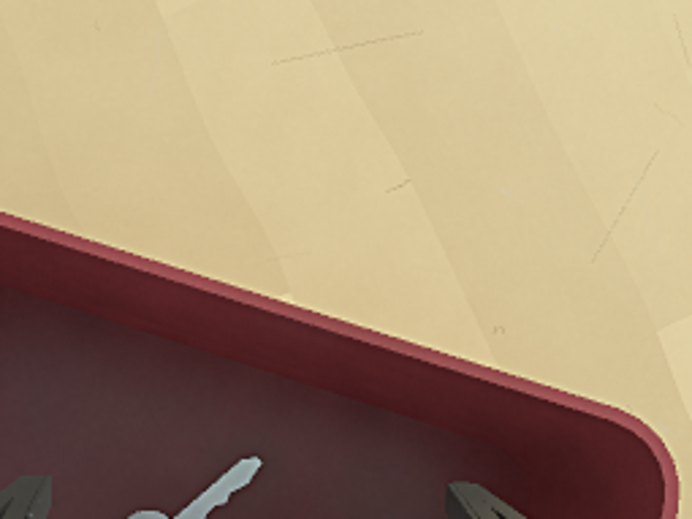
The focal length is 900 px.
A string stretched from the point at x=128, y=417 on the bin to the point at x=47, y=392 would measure 0.9 inches.
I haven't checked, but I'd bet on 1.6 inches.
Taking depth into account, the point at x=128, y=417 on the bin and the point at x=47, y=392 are 0.9 inches apart.
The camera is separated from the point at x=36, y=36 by 9.9 inches.
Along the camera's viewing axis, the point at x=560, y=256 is 10 inches out.
